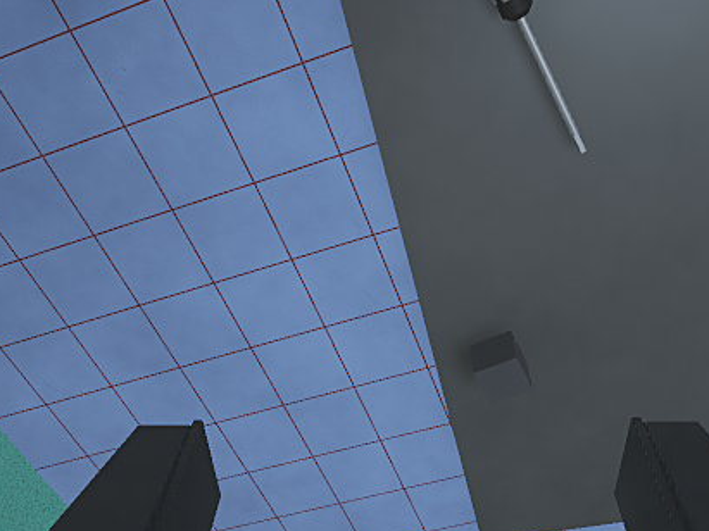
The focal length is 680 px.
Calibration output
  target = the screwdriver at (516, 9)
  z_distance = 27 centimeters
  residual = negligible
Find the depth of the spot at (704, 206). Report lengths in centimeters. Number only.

32

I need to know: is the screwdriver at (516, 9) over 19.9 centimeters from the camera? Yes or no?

Yes

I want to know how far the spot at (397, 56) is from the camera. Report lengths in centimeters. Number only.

29.7

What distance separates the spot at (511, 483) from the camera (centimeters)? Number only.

42.4

